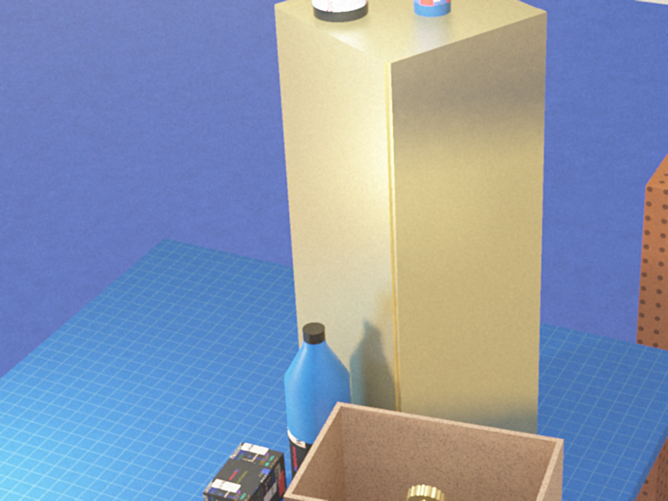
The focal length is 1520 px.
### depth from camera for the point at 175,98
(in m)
approx. 5.6 metres

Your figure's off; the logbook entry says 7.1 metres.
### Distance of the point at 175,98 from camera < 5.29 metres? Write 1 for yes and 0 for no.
0

